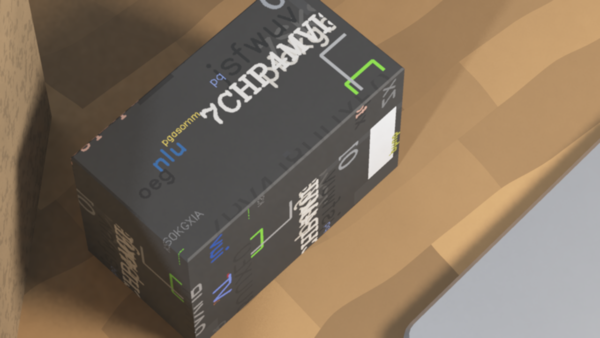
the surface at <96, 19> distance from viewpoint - 97 centimeters
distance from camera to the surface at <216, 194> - 83.5 centimeters
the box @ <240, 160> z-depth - 84.2 centimeters
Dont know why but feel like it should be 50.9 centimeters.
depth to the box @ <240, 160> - 84.2 centimeters
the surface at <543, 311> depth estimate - 88.5 centimeters
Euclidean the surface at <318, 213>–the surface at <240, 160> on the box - 6.5 centimeters
